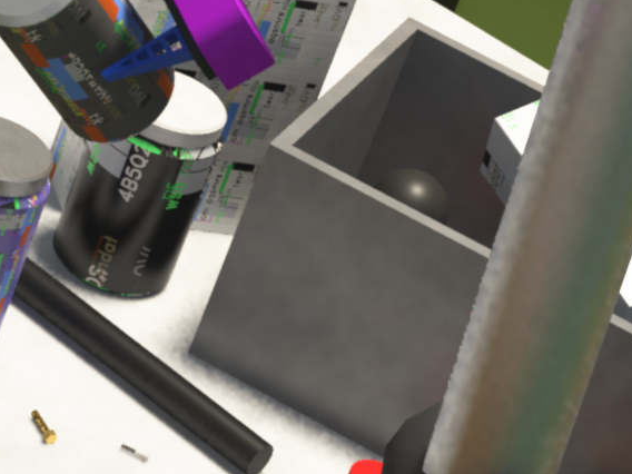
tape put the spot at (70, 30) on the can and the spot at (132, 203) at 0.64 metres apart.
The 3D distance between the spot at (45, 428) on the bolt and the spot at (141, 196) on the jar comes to 0.24 metres.
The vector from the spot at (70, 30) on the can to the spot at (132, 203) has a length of 0.64 metres.
